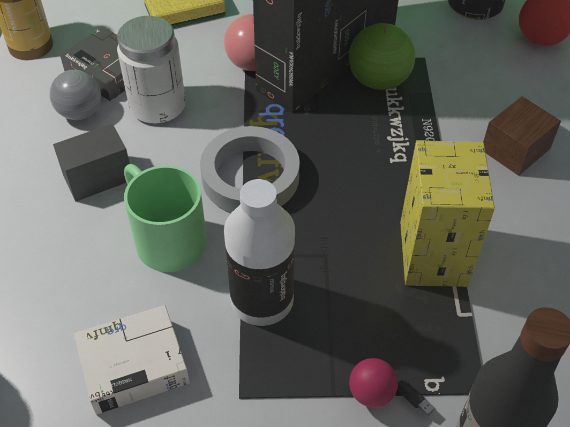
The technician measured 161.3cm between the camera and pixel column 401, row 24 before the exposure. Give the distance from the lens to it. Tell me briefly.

The answer is 161.3cm.

